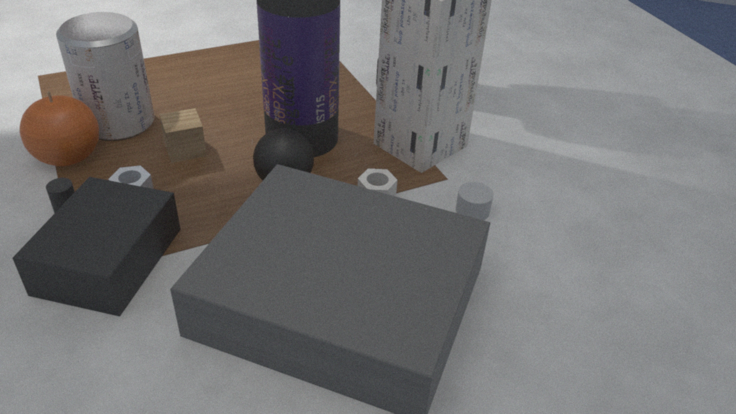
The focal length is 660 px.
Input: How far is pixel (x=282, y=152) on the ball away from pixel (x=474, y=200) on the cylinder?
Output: 178 mm
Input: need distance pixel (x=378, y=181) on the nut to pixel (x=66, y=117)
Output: 293 mm
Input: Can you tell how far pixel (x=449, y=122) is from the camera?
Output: 649 mm
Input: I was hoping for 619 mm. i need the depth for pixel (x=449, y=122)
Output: 649 mm
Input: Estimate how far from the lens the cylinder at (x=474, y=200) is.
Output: 595 mm
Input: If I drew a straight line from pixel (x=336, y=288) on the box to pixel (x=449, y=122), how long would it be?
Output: 254 mm
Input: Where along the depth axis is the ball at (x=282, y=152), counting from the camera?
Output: 591 mm
